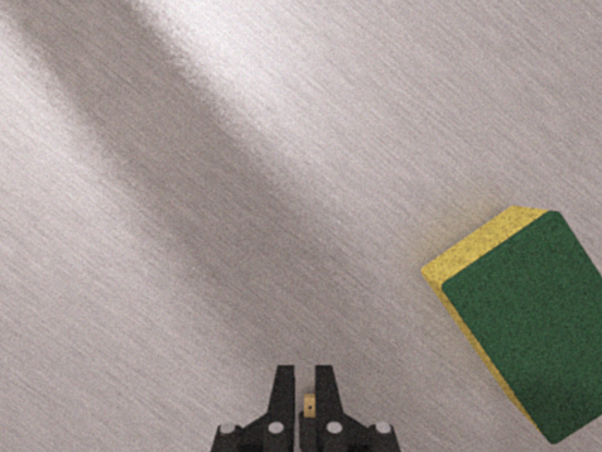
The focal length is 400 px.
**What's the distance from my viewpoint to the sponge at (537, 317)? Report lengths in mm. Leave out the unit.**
189

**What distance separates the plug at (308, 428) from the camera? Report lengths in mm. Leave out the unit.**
227

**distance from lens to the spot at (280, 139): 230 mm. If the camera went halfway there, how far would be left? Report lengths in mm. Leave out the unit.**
115

